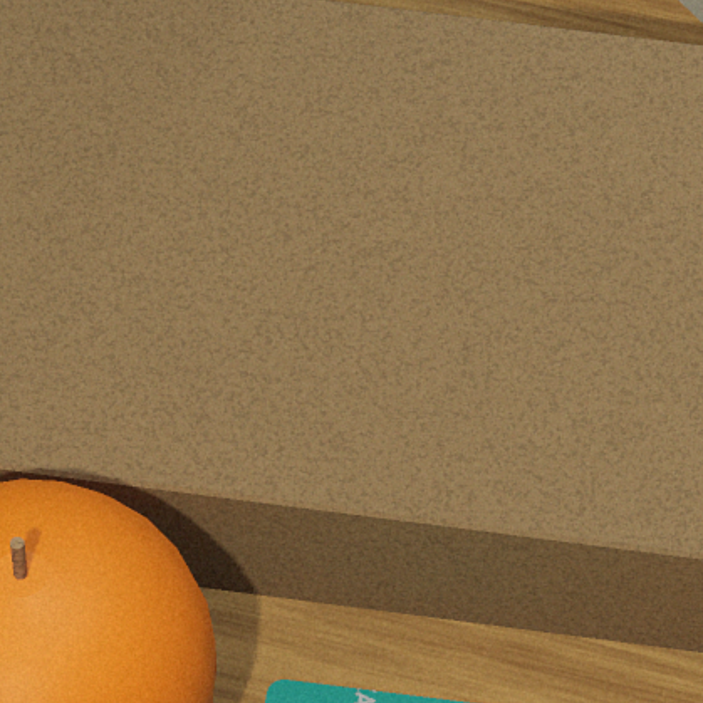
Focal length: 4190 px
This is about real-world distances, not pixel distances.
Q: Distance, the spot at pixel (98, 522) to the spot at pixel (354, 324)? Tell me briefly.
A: About 7.9 cm apart.
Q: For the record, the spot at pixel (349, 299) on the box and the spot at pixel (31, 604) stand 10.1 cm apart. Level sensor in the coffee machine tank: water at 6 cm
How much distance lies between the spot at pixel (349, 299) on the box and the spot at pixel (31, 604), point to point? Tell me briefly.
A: Straight line: 10.1 cm.
